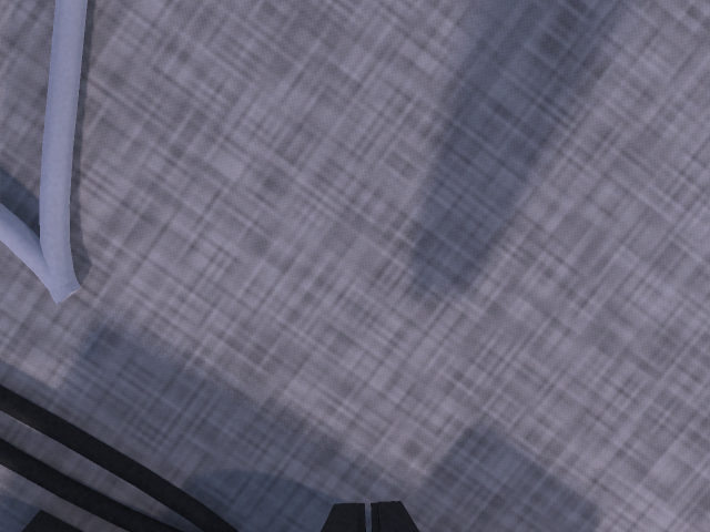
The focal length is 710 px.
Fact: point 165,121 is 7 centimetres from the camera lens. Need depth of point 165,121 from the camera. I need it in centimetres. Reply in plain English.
Along the camera's viewing axis, point 165,121 is 7 centimetres out.
